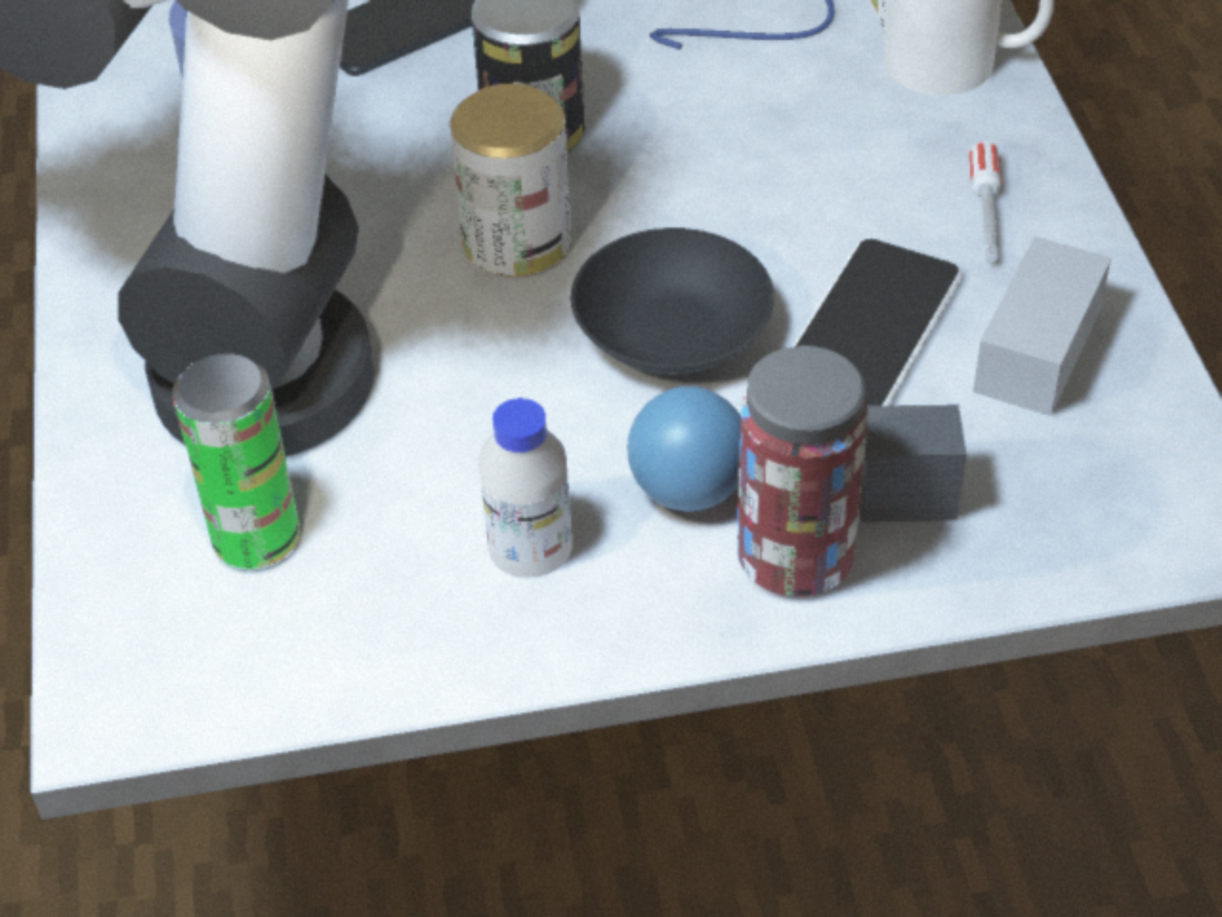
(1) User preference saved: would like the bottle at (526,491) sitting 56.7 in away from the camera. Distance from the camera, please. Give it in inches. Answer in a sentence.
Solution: It's about 45.6 in away.
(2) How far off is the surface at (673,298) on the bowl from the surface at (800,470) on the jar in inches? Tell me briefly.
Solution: Around 11.1 in.
